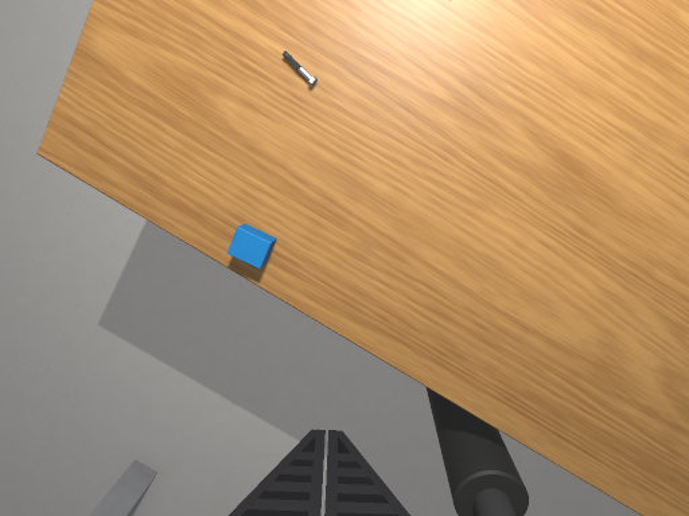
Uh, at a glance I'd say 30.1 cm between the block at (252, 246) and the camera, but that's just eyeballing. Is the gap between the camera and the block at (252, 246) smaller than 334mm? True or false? False.
